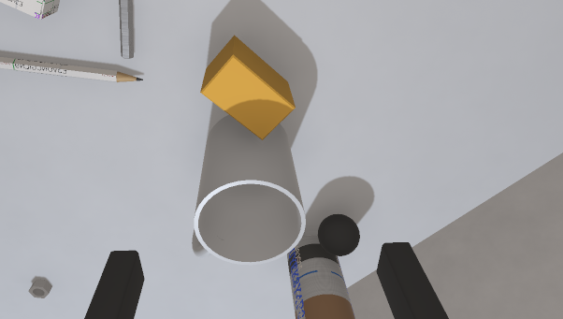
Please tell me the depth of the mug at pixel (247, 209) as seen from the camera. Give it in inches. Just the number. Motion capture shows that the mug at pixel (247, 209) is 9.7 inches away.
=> 9.7
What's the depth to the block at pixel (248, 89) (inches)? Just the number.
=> 7.7
